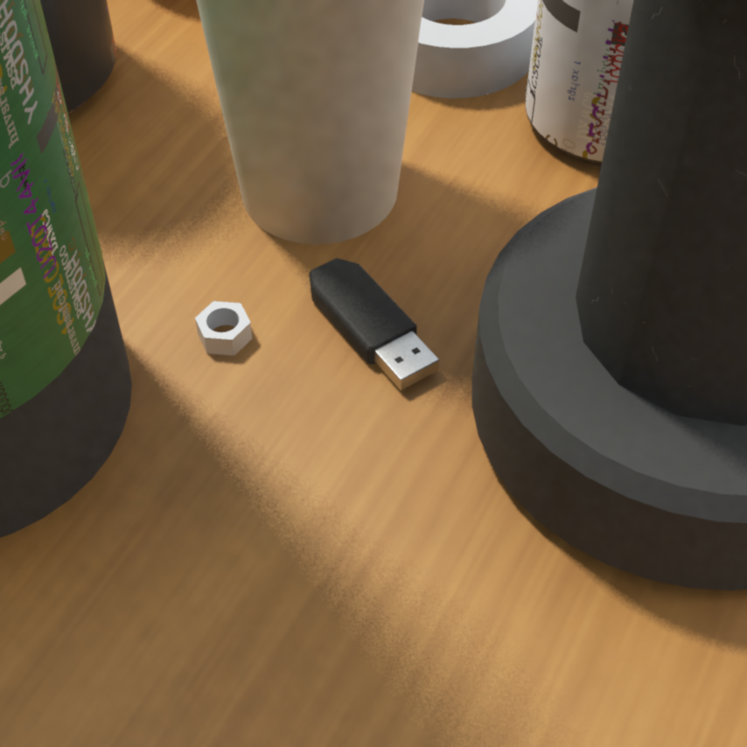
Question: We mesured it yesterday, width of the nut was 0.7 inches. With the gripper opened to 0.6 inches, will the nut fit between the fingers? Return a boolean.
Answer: False

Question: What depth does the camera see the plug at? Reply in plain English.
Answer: 15.4 inches from the camera.

